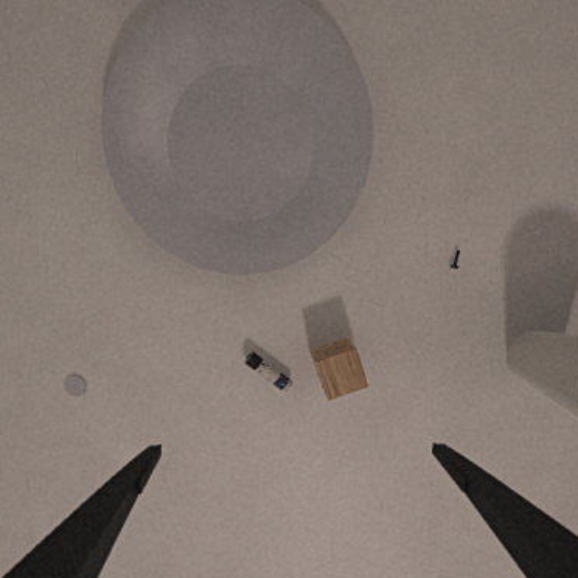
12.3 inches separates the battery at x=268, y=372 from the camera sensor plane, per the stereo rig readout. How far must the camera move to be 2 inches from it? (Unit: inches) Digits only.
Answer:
10.3
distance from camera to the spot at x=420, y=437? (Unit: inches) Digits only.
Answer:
13.6
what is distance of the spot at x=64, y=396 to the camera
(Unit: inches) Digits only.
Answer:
12.4
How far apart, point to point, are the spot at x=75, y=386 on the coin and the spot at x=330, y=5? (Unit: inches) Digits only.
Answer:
16.4
